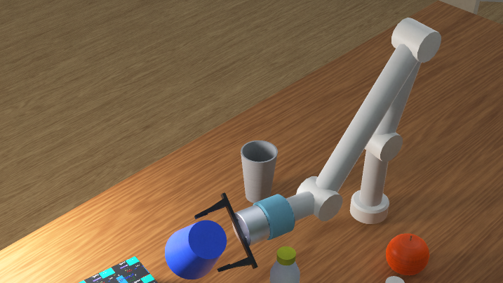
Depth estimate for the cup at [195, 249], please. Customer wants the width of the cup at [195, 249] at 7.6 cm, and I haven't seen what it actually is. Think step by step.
Real span ≈ 8.1 cm
Edge pixels: (178, 230), (213, 265)
Apparent span = √((213 − 178)² + (265 − 230)²) = 49 px
Focal length ≈ 770 px
Depth = focal length × real span ÷ apparent span = 770 × 8.1 ÷ 49 = 127.3 cm
